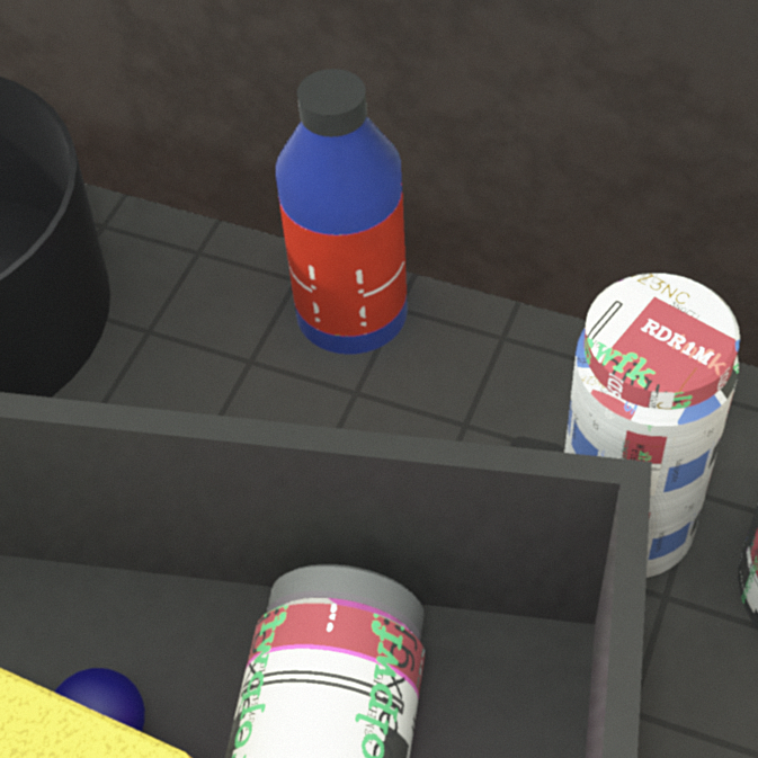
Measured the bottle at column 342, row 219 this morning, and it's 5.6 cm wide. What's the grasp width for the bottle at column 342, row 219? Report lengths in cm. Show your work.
True span ≈ 5.6 cm (your figure)
No estimate is needed, so the answer is 5.6 cm.
